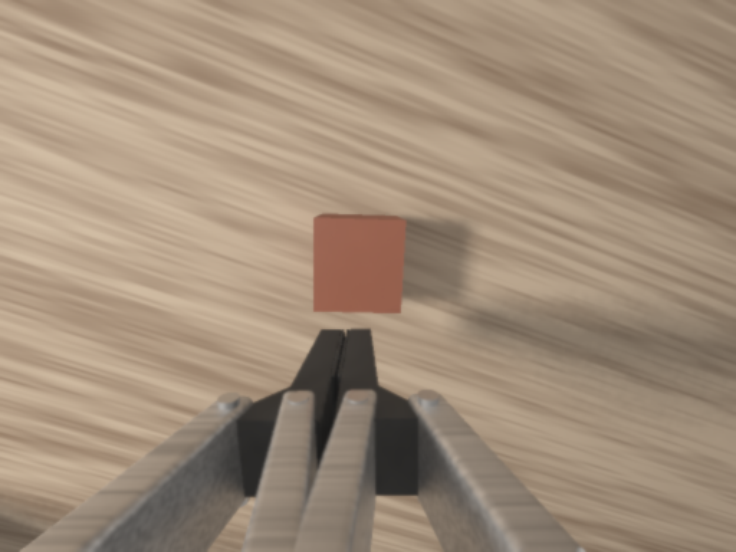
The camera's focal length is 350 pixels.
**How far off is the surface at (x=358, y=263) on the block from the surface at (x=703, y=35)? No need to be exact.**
approximately 8 inches

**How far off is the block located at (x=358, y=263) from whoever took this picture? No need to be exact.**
approximately 6 inches

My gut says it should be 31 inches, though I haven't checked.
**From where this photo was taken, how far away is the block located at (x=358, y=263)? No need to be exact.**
approximately 6 inches

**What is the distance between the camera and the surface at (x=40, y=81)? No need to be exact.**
approximately 6 inches

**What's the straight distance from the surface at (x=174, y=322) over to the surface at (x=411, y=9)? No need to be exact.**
approximately 8 inches

